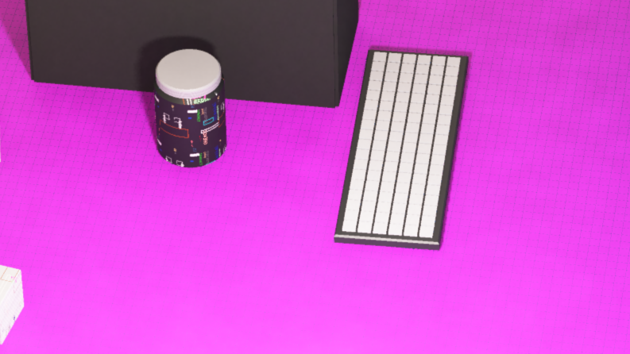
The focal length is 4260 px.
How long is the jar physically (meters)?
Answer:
0.15 m.
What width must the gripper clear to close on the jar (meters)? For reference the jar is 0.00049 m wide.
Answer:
I think there's been a mix-up: it looks like 0.09 m, not 0.00049 m.
